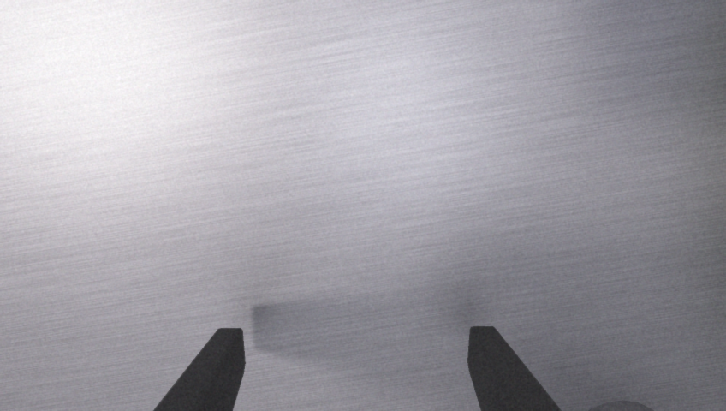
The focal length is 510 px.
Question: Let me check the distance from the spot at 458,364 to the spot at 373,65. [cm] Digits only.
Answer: 5.6

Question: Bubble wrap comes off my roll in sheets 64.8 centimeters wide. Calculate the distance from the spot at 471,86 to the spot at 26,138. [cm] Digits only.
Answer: 7.1

